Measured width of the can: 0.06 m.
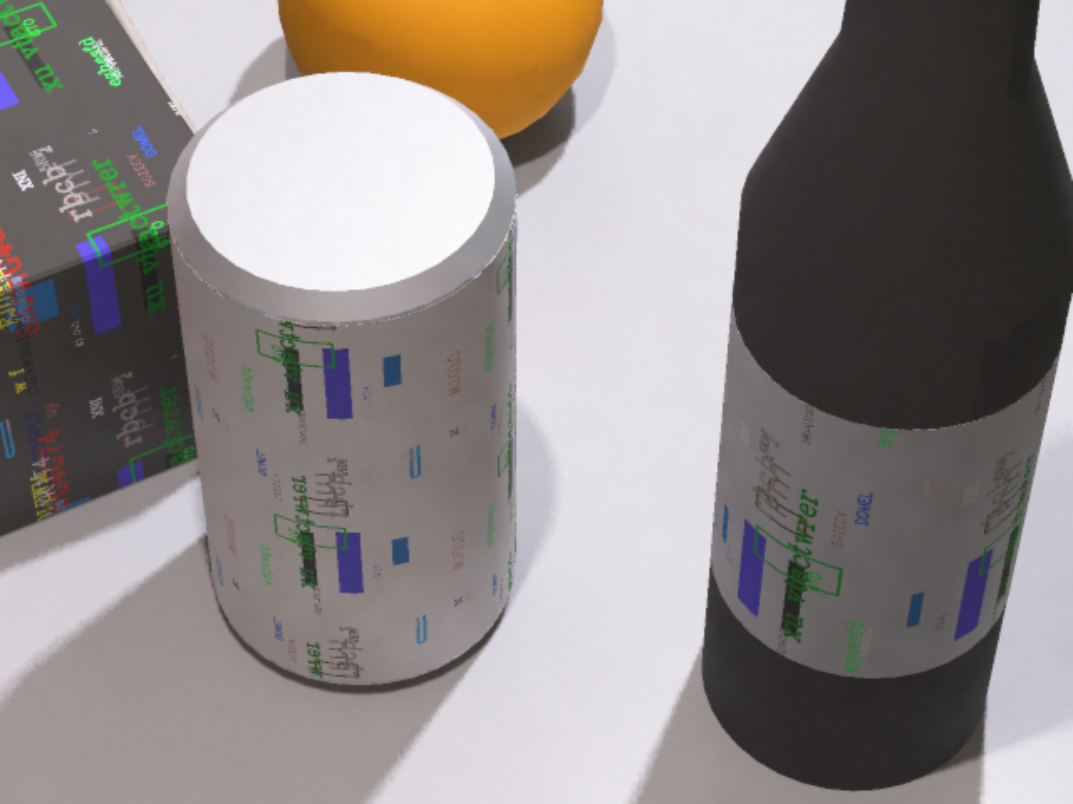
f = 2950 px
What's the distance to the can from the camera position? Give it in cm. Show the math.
Actual span = 6.0 cm (given)
Edges: (188, 378), (515, 378)
Span in the image = 515 - 188 = 327 px
Depth = focal length · actual span / span in the image = 2950 · 6.0 / 327 = 54.1 cm
